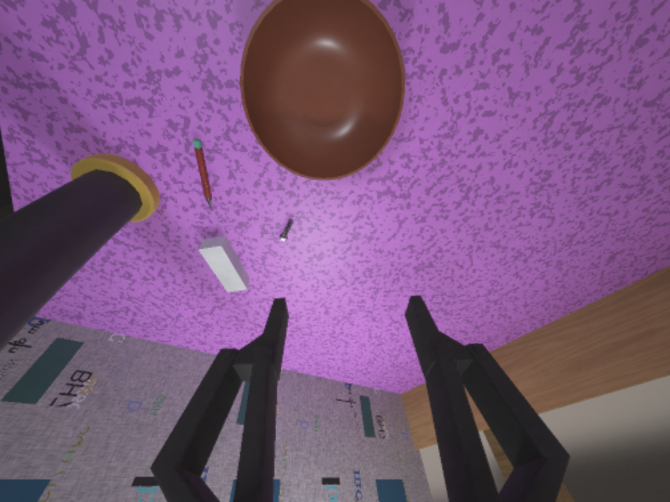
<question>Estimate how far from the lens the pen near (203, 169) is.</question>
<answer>30.1 centimeters</answer>
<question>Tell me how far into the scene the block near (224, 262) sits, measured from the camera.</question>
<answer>38.2 centimeters</answer>
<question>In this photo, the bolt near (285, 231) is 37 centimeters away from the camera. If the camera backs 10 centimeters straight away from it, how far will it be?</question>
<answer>47 centimeters</answer>
